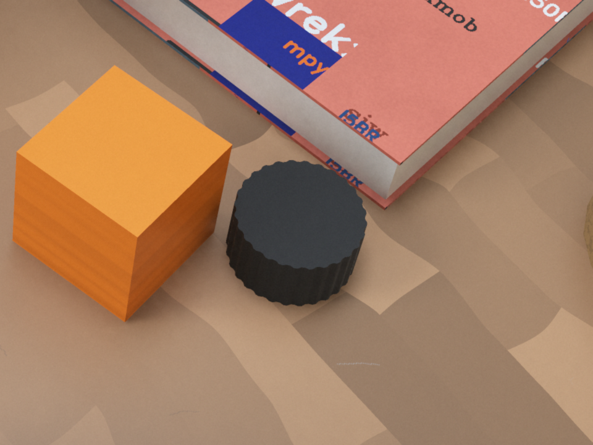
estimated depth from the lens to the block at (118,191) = 37 centimetres.
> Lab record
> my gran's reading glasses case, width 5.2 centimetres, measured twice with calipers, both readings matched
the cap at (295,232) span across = 3 centimetres.
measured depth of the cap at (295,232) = 39.2 centimetres.
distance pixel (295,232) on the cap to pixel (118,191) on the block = 4.6 centimetres.
